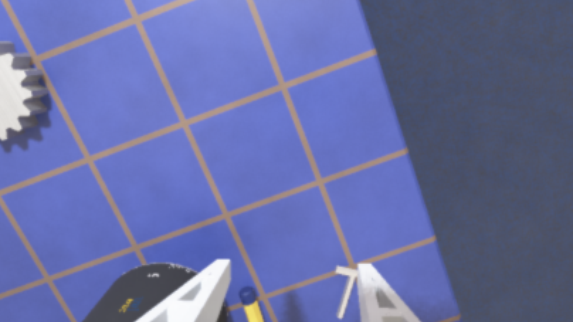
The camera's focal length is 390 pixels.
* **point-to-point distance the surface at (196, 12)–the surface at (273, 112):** 0.063m
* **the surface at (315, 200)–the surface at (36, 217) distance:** 0.158m
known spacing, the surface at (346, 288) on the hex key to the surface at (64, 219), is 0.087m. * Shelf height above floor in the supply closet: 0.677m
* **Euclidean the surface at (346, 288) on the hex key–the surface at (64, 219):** 0.087m
